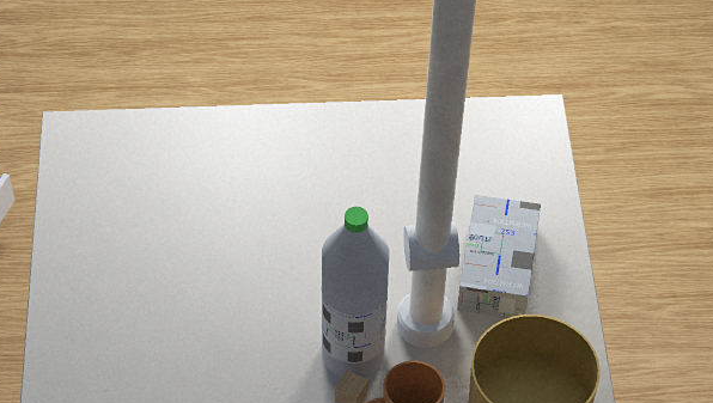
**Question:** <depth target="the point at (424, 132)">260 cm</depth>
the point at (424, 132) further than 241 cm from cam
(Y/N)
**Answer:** Y

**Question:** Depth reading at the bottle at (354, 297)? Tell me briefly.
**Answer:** 277 cm from the camera.

